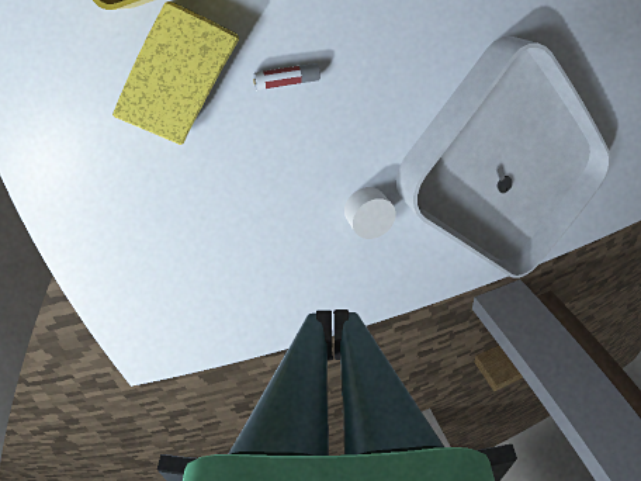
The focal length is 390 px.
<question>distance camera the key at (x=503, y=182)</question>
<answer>approximately 16 inches</answer>
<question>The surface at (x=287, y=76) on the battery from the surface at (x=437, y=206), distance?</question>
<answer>approximately 8.4 inches</answer>
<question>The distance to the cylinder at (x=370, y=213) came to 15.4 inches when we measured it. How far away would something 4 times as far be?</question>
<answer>61.6 inches</answer>
